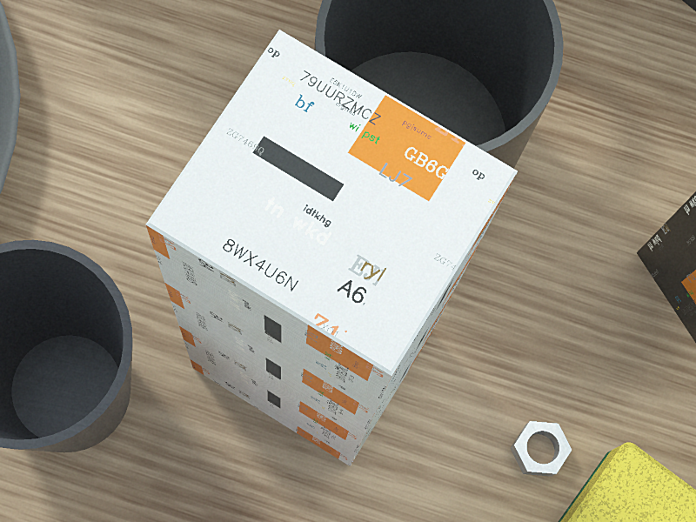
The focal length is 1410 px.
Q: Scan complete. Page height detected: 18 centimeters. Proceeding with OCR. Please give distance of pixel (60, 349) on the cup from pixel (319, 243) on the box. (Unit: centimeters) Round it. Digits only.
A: 22
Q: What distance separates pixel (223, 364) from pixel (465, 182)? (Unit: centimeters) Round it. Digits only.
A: 16
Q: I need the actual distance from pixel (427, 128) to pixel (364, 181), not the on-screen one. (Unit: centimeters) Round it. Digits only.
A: 2
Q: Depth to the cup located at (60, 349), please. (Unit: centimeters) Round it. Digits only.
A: 55
